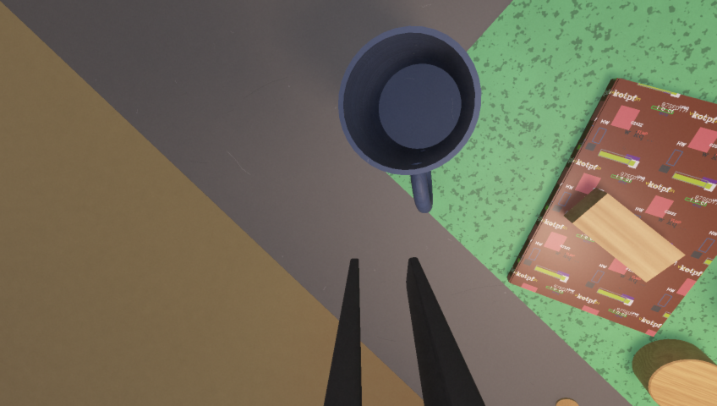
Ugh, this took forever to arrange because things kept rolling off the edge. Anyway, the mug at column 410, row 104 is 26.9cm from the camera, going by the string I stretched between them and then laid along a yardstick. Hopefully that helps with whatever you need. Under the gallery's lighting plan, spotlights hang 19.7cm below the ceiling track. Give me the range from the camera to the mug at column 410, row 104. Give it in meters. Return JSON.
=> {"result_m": 0.269}
